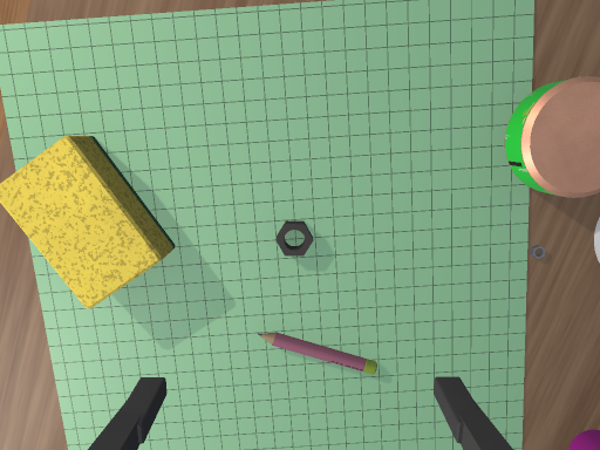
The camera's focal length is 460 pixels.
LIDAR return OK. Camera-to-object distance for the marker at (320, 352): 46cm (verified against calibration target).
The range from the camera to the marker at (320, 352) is 46cm.
